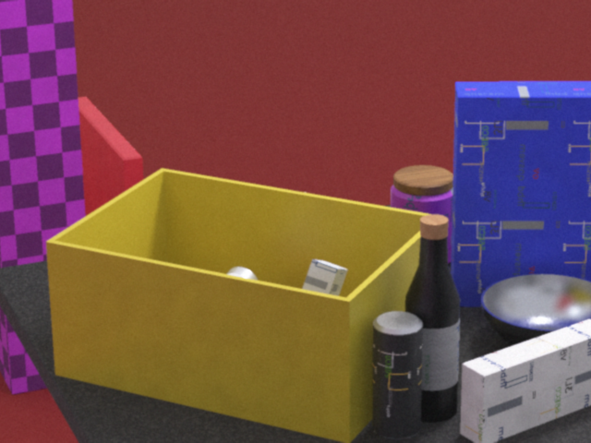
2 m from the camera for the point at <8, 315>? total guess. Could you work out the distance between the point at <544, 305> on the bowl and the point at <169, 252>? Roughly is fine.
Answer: The point at <544, 305> on the bowl and the point at <169, 252> are 0.5 m apart.
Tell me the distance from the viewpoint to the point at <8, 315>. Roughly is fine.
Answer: The camera sees the point at <8, 315> at a depth of 2.3 m.
